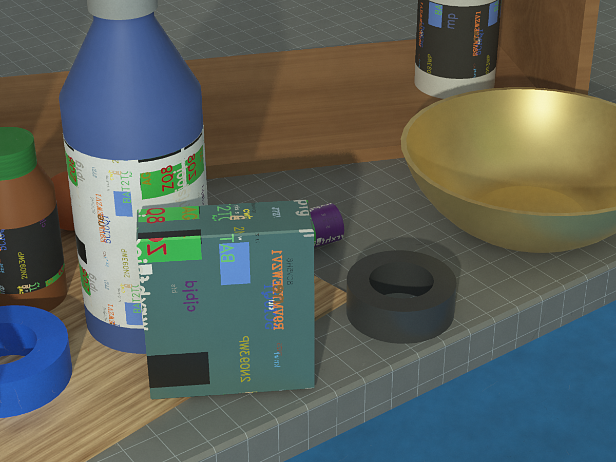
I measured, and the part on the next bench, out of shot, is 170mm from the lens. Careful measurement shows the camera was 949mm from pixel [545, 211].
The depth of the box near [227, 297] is 729mm.
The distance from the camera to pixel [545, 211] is 949mm.
